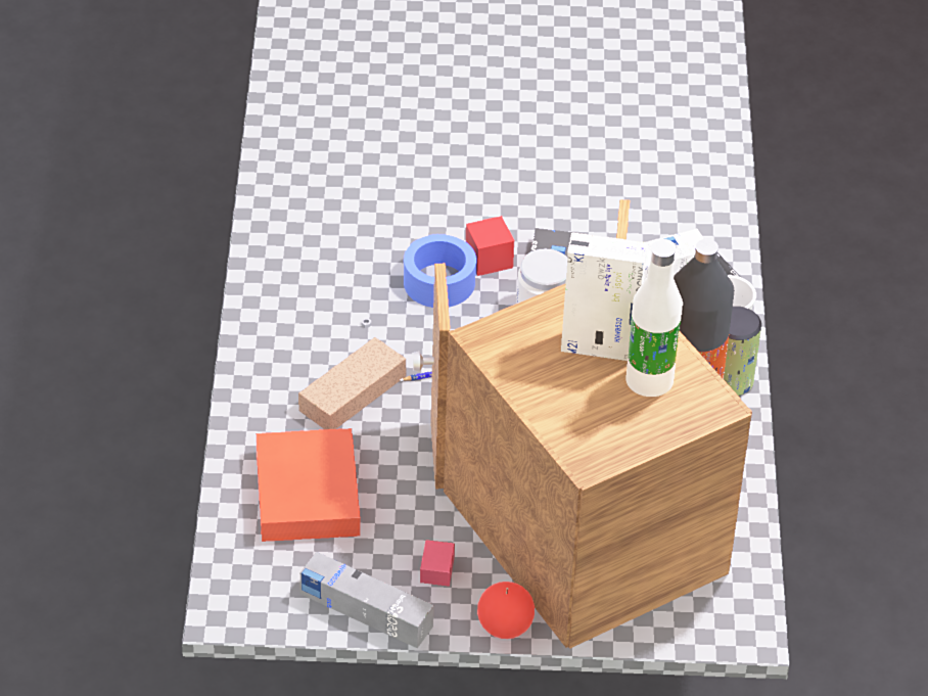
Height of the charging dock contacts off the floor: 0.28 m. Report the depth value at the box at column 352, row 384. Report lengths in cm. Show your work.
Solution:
Real size ≈ 16.1 cm
Edges: (308, 417), (396, 351)
Size in the image = sqrt((396 - 308)^2 + (417 - 351)^2) = 110 px
Focal length ≈ 2830 px
Distance = focal length * real size / size in the image = 2830 * 16.1 / 110 = 414.2 cm
